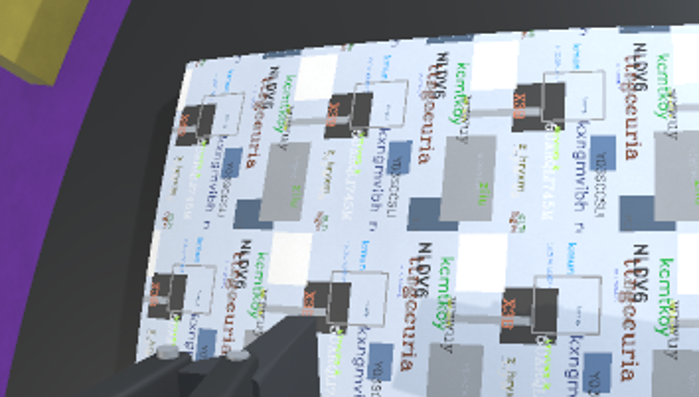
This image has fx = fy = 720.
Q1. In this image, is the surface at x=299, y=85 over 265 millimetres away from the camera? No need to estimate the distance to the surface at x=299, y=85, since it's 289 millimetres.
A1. Yes

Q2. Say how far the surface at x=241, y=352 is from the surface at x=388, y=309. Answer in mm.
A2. I get 90 millimetres.

